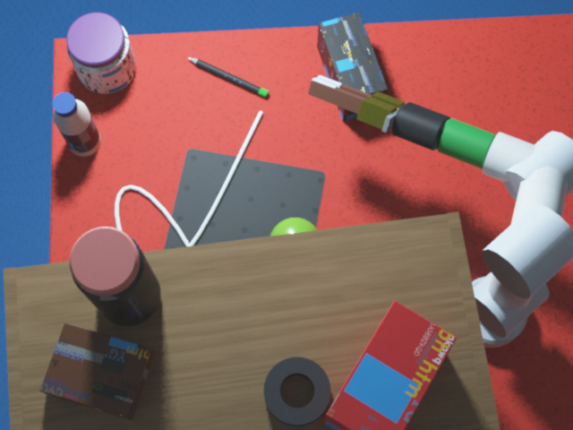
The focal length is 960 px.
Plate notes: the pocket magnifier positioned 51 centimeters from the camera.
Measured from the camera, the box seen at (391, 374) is 83.8 centimeters away.
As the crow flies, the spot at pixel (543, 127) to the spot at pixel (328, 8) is 115.4 centimeters.
